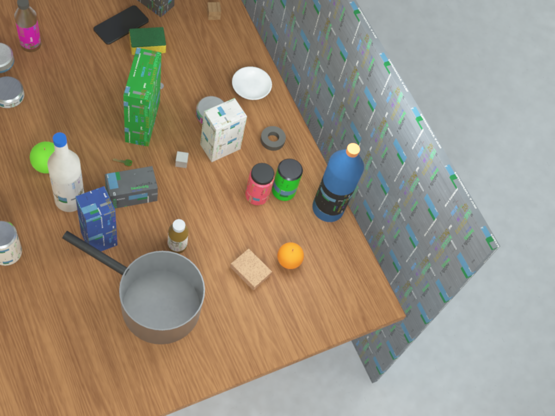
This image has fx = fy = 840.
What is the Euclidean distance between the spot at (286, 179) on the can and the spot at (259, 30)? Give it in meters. 0.82m
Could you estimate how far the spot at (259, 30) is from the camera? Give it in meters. 2.8m
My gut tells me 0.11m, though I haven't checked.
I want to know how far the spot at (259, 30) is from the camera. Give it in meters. 2.8m
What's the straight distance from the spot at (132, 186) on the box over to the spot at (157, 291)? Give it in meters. 0.27m
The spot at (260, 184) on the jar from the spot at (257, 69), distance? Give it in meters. 0.44m
